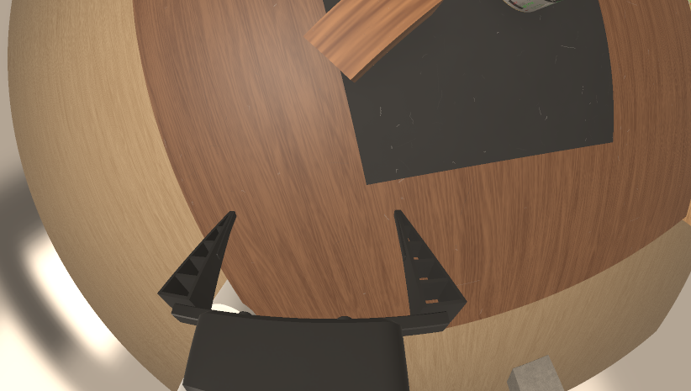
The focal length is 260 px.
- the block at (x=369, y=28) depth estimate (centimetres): 15.5
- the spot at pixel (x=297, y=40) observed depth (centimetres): 20.8
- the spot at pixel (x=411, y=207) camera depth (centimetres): 26.4
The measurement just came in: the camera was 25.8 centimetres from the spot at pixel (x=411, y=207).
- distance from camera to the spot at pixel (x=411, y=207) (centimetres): 25.8
